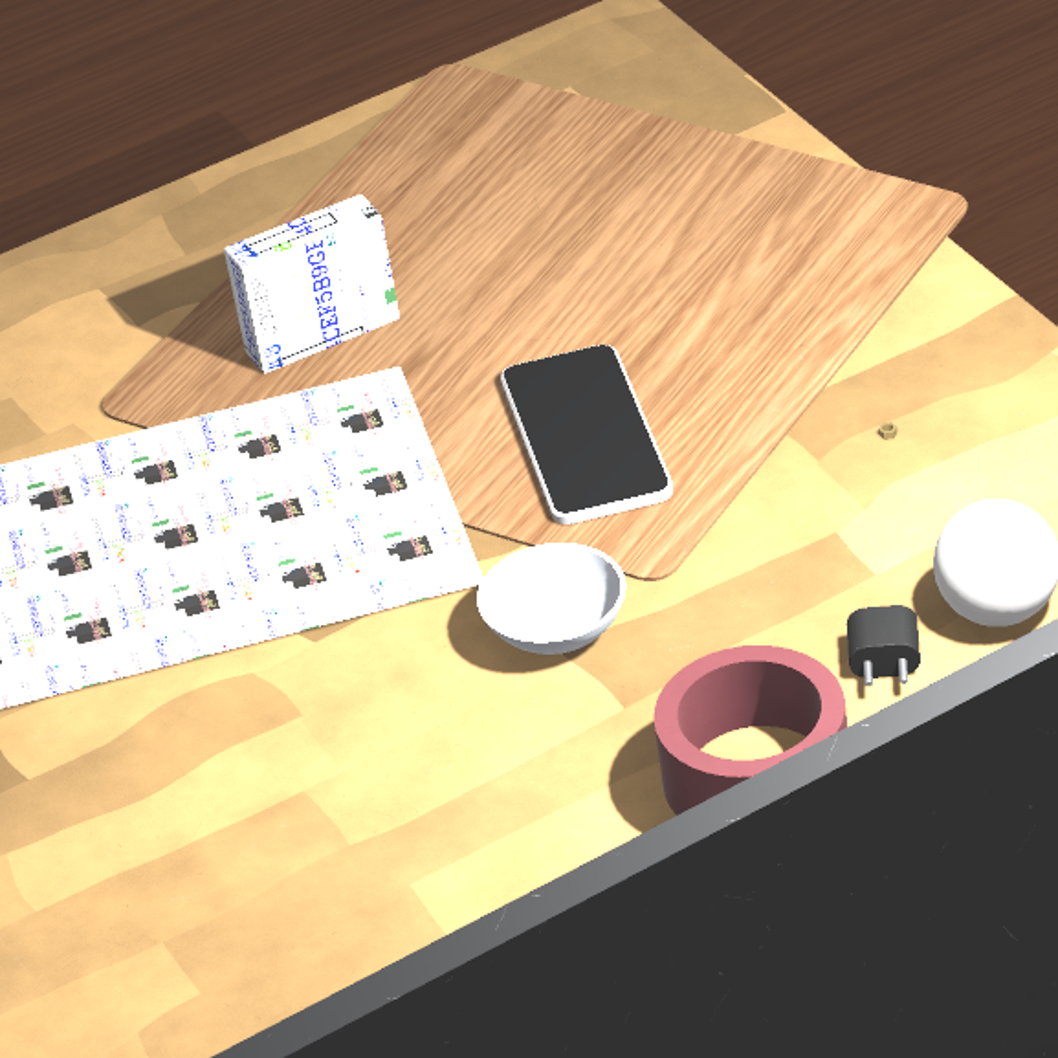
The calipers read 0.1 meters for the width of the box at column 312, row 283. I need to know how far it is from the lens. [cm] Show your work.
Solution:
Real size ~ 10.0 cm (from the question)
Endpoints: (239, 312), (387, 254)
Size in pixels = sqrt((387 - 239)**2 + (312 - 254)**2) = 159 px
Focal length ~ 4210 px
Distance = focal length * real size / size in pixels = 4210 * 10.0 / 159 = 264.8 cm
